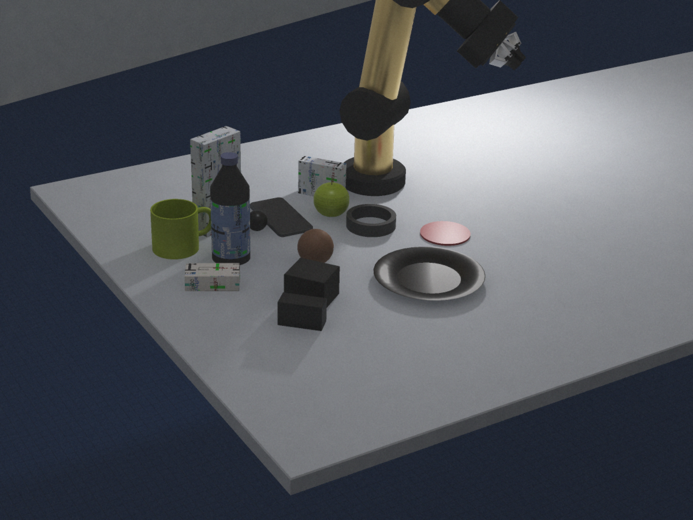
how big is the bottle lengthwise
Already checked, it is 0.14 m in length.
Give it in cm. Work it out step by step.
Actual span = 14.0 cm (as stated)
No estimate is needed, so the answer is 14.0 cm.
